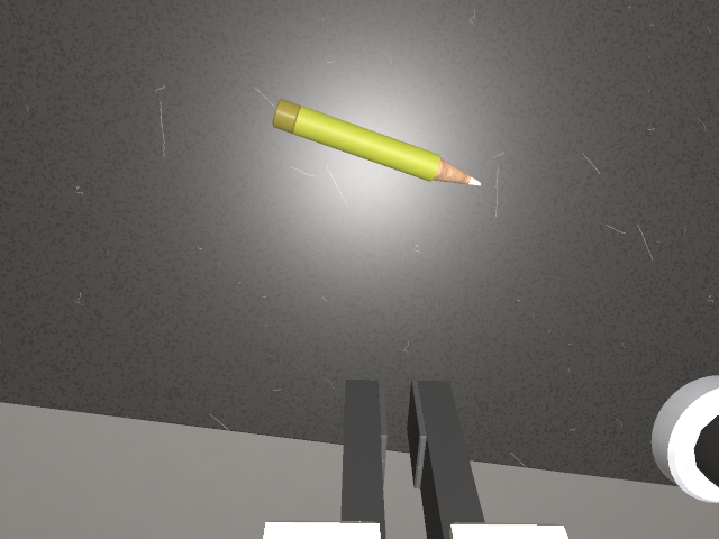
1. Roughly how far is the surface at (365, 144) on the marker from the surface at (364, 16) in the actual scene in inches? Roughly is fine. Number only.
3
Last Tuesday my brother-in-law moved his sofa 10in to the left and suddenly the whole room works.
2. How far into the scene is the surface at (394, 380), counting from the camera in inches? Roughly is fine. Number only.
13
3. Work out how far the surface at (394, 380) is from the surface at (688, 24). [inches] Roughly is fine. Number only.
12
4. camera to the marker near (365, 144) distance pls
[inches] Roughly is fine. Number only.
11
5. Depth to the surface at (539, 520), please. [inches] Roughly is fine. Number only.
42
